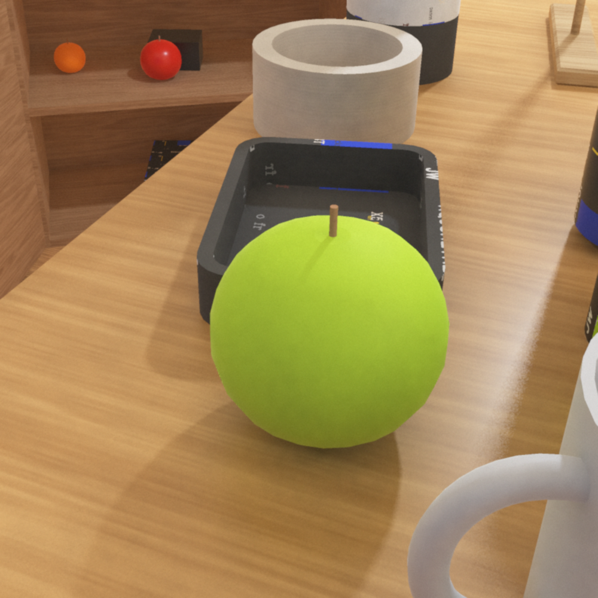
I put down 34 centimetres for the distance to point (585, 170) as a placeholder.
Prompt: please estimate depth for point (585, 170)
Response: about 41.4 centimetres

